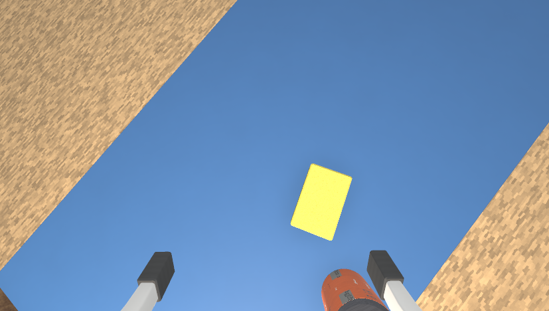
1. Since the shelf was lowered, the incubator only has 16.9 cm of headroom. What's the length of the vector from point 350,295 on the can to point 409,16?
Roughly 47.3 cm
